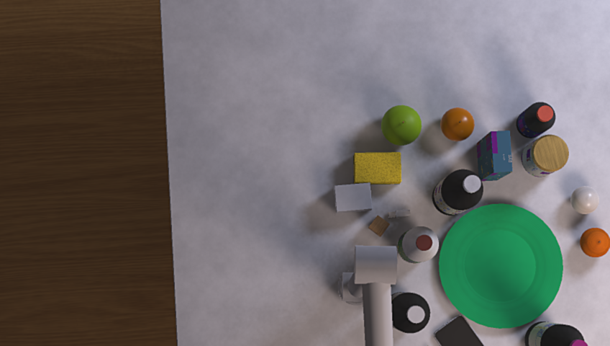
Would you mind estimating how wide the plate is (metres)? Just about 0.25 meters.
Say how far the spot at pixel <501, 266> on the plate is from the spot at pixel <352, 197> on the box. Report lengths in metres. 0.34 meters or so.
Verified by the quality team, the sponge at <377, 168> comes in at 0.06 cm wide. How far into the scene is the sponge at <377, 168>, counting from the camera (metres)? Its depth is about 2.24 meters.
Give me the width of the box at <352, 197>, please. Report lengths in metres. It's about 0.07 meters across.
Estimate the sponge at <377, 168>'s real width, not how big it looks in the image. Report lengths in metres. That 0.06 cm doesn't fit this picture. I'd estimate 0.06 meters.
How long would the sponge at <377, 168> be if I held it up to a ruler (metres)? It comes to about 0.1 meters.
